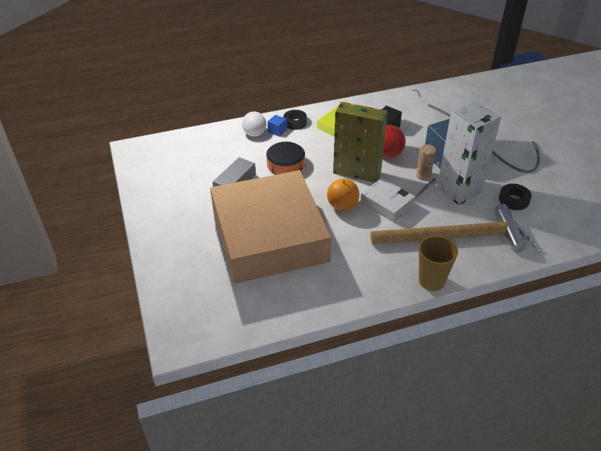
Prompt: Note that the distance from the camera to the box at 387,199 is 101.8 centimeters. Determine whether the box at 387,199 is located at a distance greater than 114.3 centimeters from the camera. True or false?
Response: False.

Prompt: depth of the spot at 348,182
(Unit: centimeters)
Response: The depth of the spot at 348,182 is 100.8 centimeters.

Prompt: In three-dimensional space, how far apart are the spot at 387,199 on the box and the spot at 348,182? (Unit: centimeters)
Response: The 3D distance between the spot at 387,199 on the box and the spot at 348,182 comes to 7 centimeters.

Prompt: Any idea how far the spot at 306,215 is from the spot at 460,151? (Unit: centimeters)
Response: A string stretched from the spot at 306,215 to the spot at 460,151 would measure 26.2 centimeters.

